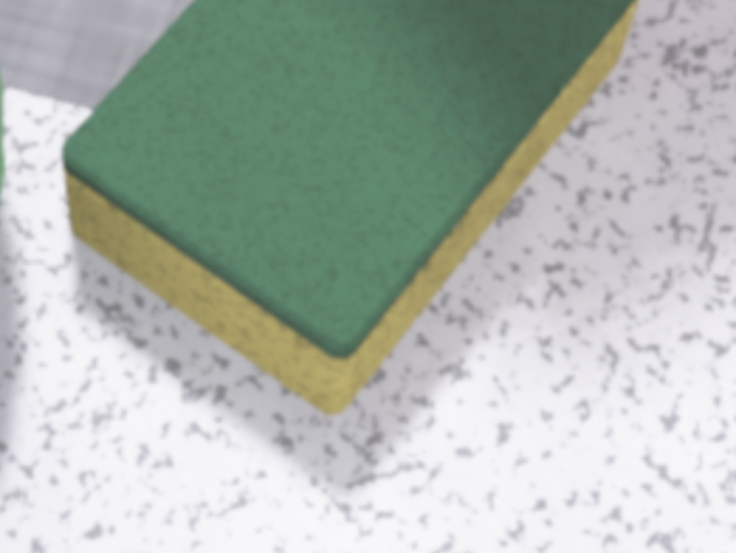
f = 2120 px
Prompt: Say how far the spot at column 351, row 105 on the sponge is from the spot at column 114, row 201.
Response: About 4.6 cm.

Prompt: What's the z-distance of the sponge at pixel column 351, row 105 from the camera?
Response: The depth is 38.1 cm.

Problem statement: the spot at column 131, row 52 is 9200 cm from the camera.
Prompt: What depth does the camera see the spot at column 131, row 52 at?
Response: About 42 cm, going by the photo. Is 9200 cm a typo?

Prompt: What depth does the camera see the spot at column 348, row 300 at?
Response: Depth: 36.5 cm.

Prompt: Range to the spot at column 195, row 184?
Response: It's roughly 37.2 cm from the lens.

